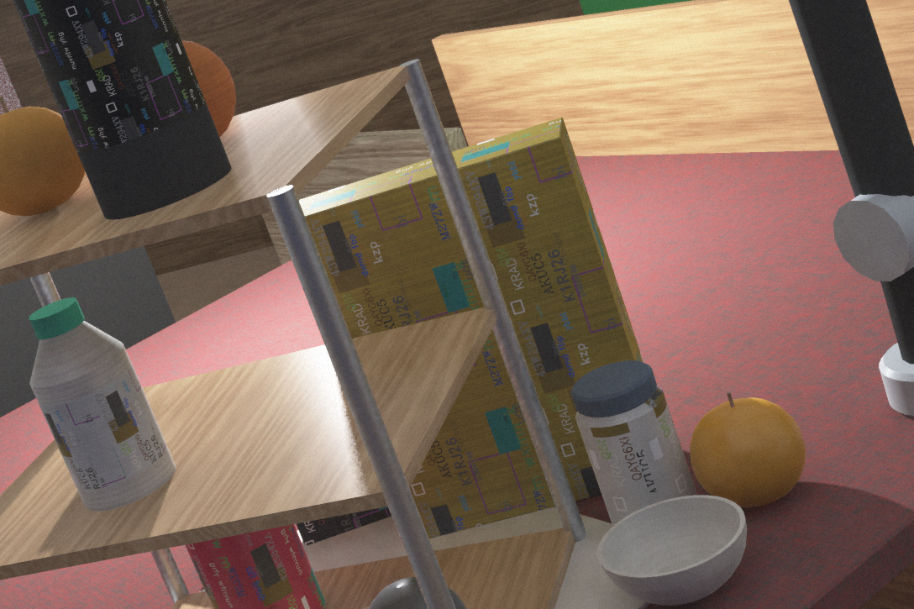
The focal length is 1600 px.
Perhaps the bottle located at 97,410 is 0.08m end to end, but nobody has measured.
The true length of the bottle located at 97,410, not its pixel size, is 0.128m.
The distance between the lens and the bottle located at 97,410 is 0.937m.
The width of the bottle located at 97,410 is 0.059m.
